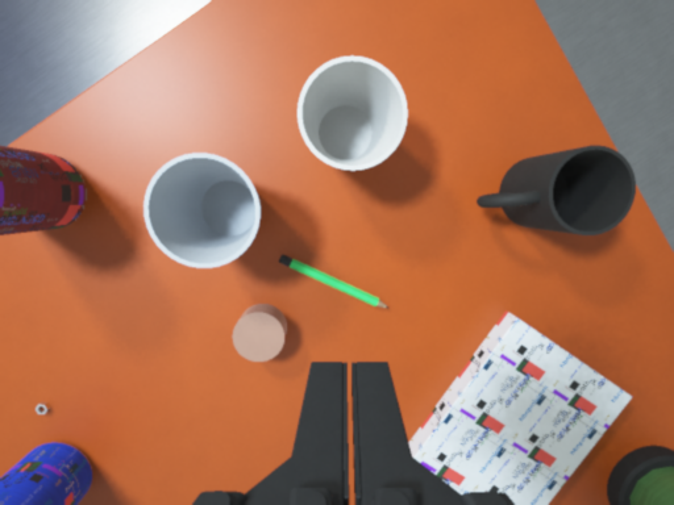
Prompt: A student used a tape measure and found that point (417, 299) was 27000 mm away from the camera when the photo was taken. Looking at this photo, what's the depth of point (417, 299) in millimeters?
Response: About 391 mm, going by the photo. Is 27000 mm a typo?

